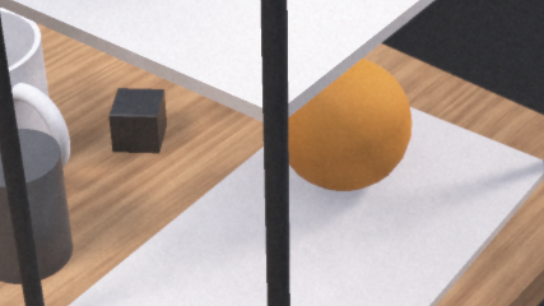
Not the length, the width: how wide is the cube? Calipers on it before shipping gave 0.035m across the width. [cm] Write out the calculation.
Actual size = 3.5 cm (from the question)
So the width is 3.5 cm.
